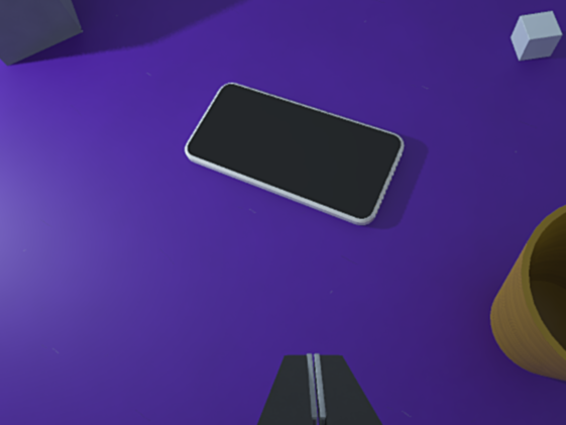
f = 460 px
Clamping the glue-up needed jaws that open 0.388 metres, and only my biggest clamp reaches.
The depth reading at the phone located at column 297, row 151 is 0.335 metres.
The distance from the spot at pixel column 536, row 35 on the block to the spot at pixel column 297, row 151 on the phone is 0.191 metres.
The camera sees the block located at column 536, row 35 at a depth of 0.327 metres.
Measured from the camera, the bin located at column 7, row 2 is 0.374 metres away.
